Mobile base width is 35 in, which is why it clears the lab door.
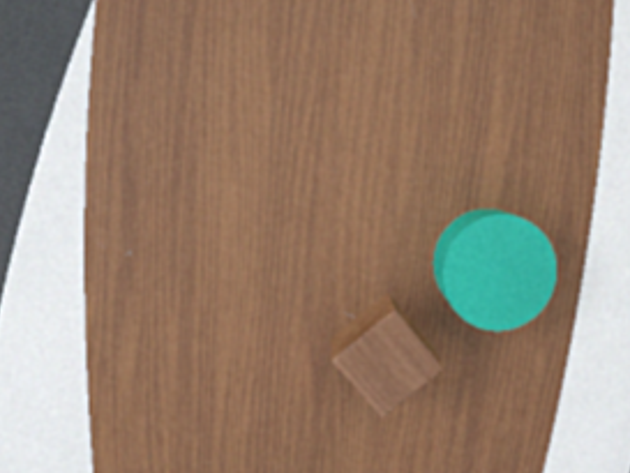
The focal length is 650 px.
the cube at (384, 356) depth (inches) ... 12
